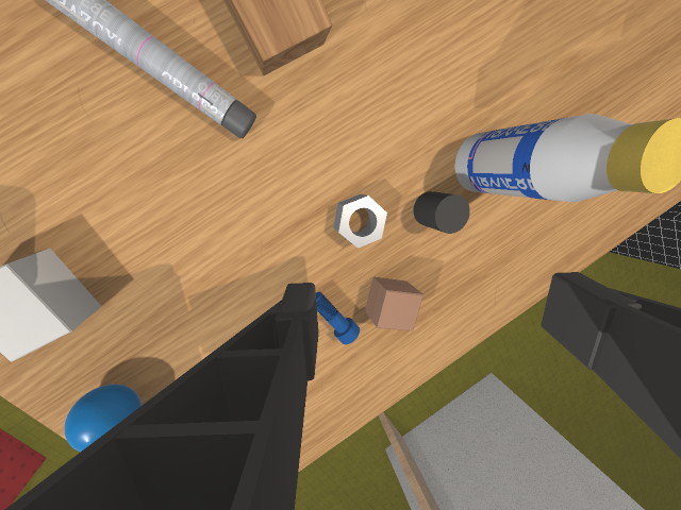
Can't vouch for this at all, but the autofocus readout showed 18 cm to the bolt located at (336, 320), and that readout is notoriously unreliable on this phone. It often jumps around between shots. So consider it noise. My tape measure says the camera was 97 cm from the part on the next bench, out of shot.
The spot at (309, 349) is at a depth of 7 cm.
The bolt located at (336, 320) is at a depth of 22 cm.
